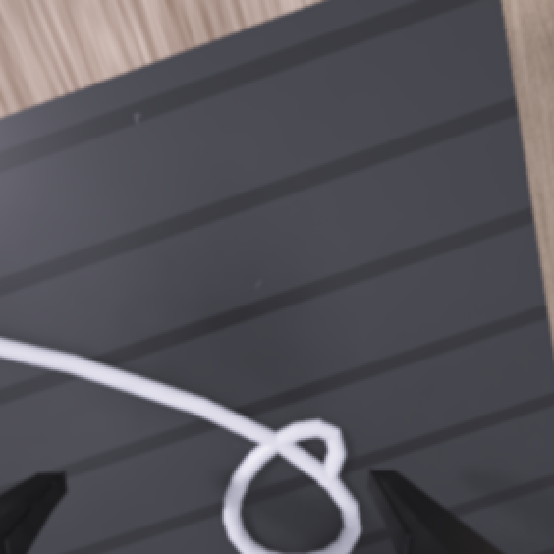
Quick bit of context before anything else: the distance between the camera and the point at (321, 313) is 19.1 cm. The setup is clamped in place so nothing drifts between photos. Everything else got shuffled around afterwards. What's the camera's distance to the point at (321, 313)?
You said it's 19.1 cm.
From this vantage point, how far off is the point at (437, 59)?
19.4 cm from the camera.
